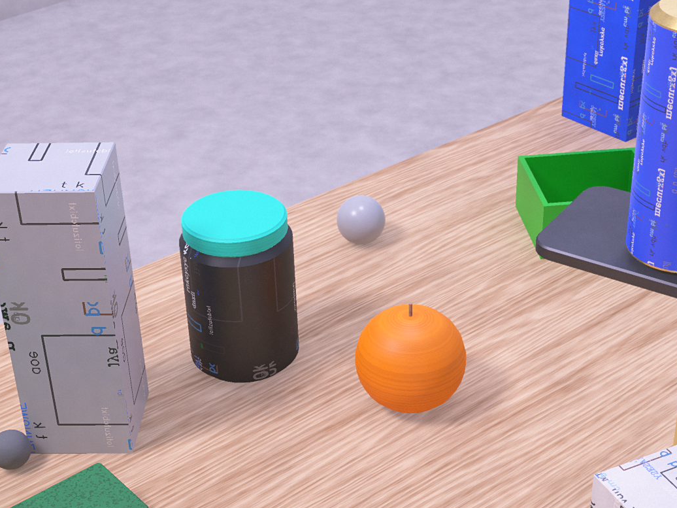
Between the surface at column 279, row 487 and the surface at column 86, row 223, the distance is 21.7 centimeters.
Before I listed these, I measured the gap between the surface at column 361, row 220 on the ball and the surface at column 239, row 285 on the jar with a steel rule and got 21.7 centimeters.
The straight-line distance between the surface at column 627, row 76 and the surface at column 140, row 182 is 172.2 centimeters.
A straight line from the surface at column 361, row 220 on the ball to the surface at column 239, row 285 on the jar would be 21.7 centimeters long.
